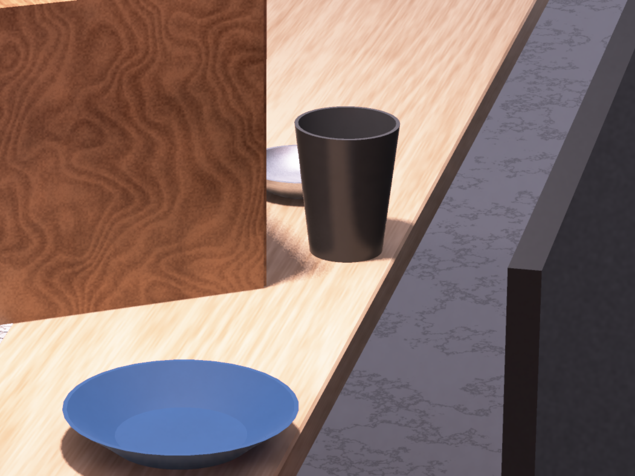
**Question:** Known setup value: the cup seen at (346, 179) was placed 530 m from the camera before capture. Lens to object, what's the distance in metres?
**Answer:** It looks closer to 2.34 m, so I'd double-check that 530 m.

